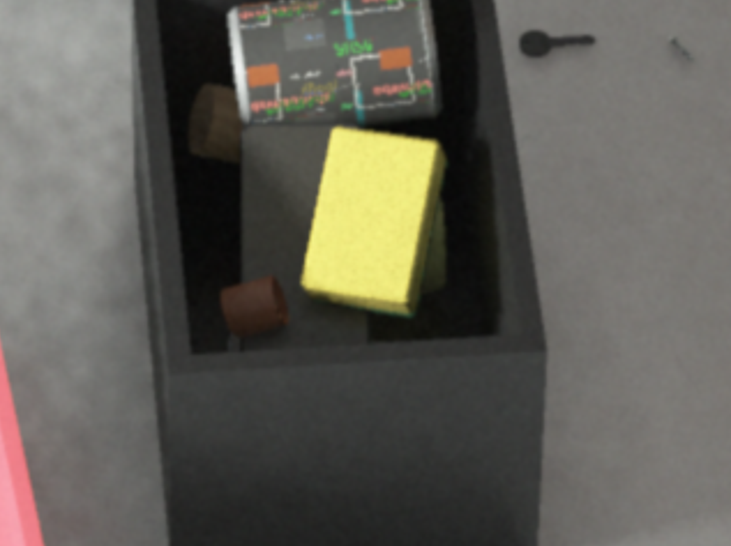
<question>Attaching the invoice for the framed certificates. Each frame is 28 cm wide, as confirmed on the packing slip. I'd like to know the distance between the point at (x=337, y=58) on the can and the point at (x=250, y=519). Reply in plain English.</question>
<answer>I get 26 cm.</answer>
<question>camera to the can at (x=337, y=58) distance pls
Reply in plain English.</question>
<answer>I'd say 348 cm.</answer>
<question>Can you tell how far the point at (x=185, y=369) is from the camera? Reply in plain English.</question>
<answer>Estimated at 334 cm.</answer>
